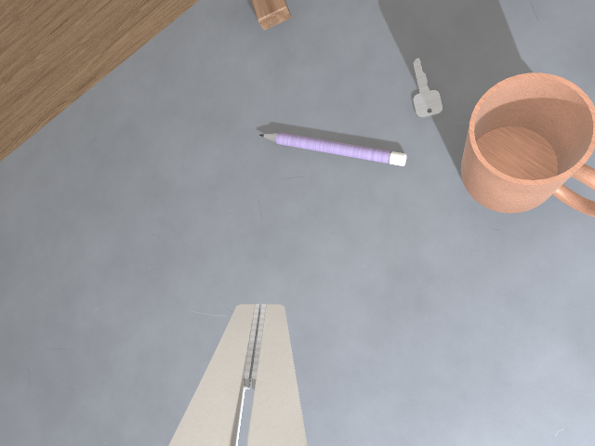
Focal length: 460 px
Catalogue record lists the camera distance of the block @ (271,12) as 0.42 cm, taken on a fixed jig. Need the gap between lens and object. That 0.42 cm doesn't fit this picture. I'd estimate 0.418 metres.
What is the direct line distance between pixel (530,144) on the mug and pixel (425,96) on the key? Approx. 0.089 metres
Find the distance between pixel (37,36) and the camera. Approx. 1.788 metres
